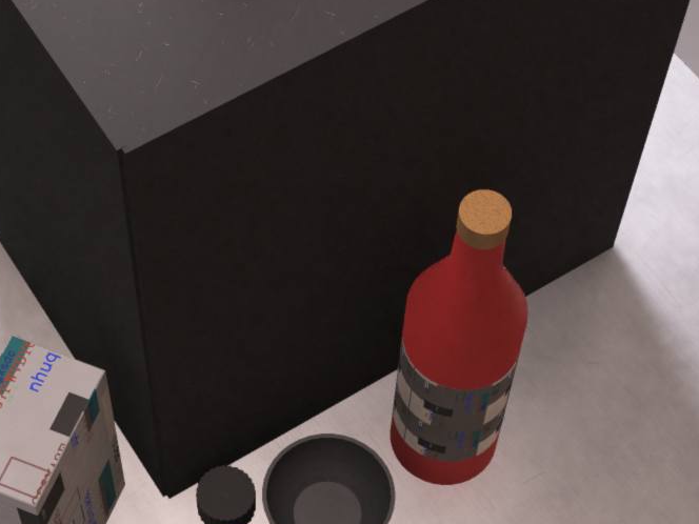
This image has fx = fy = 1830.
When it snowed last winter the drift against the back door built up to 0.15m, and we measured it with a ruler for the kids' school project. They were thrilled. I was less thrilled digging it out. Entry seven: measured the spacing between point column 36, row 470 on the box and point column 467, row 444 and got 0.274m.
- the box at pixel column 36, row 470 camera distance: 0.985m
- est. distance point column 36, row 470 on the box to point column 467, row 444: 0.274m
